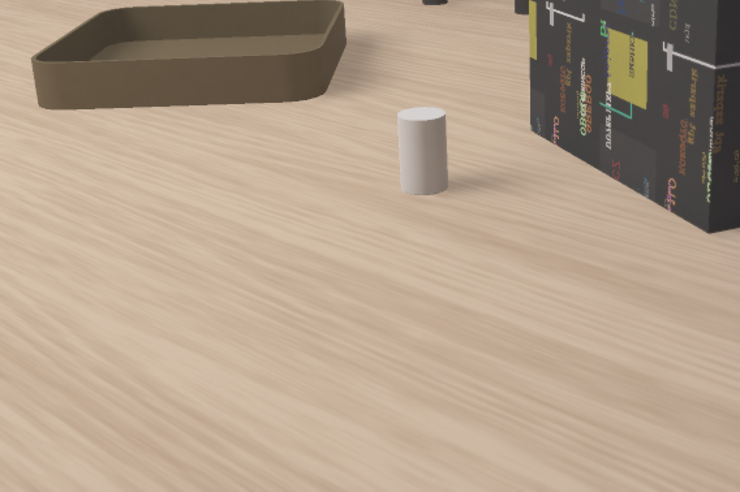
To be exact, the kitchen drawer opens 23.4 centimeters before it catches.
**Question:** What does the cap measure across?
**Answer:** I'd say 1.6 centimeters.

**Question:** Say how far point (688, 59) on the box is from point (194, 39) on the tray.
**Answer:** It's about 37.2 centimeters.

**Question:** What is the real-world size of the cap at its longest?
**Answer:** Probably 3.1 centimeters.

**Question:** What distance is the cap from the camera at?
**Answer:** 40.1 centimeters, roughly.

